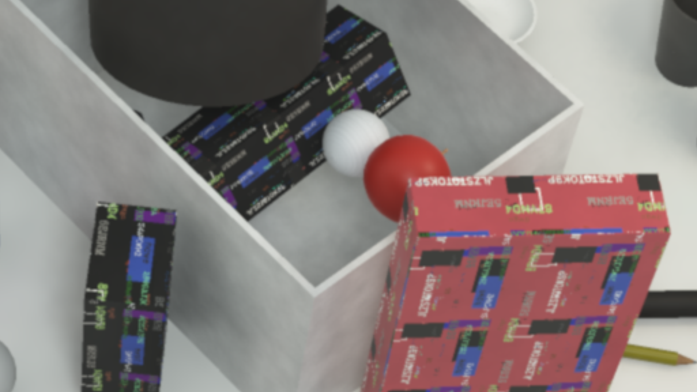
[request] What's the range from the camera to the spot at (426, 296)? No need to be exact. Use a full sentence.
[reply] The distance between the lens and the spot at (426, 296) is 1.7 m.
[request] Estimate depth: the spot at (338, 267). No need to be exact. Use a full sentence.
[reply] Along the camera's viewing axis, the spot at (338, 267) is 2 m out.
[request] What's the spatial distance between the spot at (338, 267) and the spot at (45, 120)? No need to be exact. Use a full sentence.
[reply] The 3D distance between the spot at (338, 267) and the spot at (45, 120) comes to 0.3 m.
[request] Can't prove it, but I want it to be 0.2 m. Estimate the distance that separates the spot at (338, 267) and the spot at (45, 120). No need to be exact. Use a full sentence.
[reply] As the crow flies, the spot at (338, 267) to the spot at (45, 120) is 0.3 m.
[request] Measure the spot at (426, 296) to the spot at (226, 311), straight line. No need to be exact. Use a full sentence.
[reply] Taking depth into account, the spot at (426, 296) and the spot at (226, 311) are 0.2 m apart.
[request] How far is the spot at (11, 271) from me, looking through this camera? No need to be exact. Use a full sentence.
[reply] The spot at (11, 271) is at a depth of 2 m.
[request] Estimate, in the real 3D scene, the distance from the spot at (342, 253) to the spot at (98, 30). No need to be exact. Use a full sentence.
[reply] The straight-line distance between the spot at (342, 253) and the spot at (98, 30) is 0.3 m.
